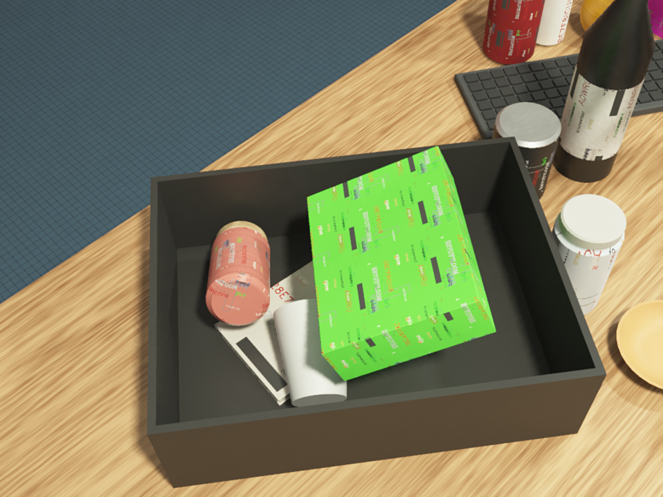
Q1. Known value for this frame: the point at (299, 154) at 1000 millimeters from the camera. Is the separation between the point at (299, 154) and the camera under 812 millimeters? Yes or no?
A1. No

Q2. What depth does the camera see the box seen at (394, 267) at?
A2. About 700 millimeters

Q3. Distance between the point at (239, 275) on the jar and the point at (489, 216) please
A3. About 321 millimeters

